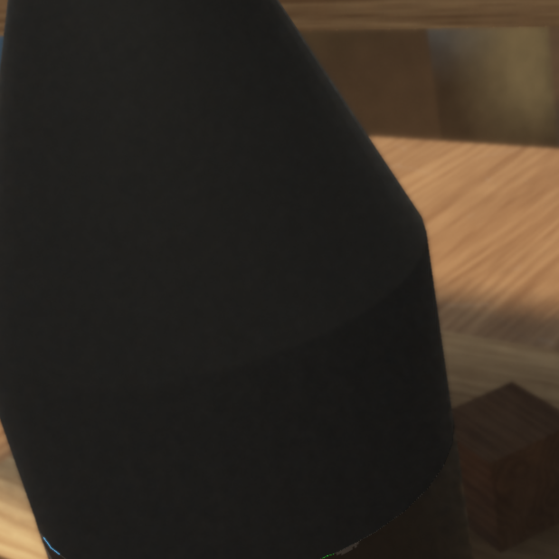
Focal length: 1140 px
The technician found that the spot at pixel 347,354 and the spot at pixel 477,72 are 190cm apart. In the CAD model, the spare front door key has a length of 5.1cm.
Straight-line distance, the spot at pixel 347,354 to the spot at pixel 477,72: 190cm.
